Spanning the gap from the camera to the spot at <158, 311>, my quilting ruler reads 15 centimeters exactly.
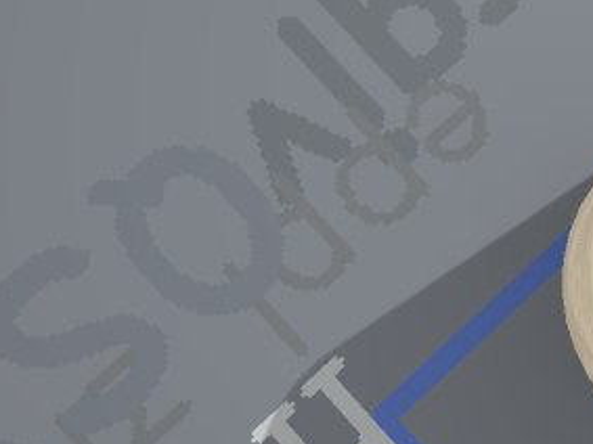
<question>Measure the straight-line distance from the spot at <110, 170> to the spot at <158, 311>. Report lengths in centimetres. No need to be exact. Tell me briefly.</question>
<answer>Straight-line distance, the spot at <110, 170> to the spot at <158, 311>: 2 centimeters.</answer>
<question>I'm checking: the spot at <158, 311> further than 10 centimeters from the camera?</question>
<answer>yep</answer>
